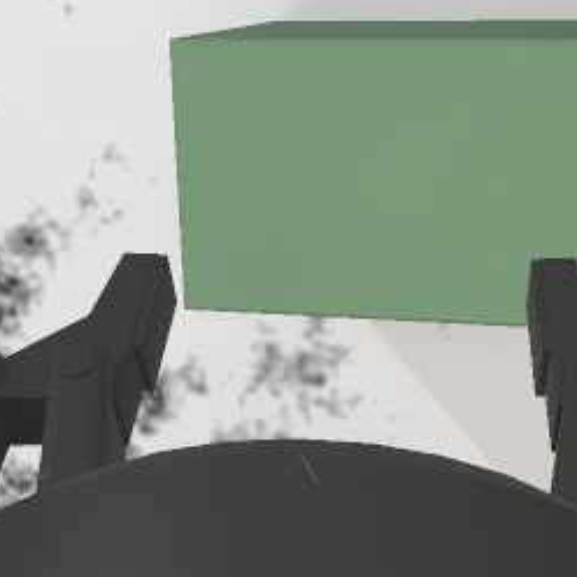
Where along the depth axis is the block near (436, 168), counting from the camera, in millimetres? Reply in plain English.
Maybe 191 millimetres.

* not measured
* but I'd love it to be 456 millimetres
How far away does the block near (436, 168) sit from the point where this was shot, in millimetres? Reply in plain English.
Around 191 millimetres.

